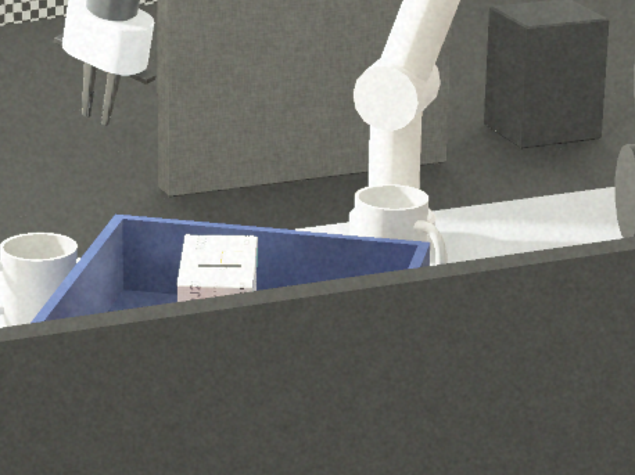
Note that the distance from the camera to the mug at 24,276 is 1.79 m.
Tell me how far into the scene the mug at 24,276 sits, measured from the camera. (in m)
1.79 m
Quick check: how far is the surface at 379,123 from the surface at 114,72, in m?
roughly 0.23 m
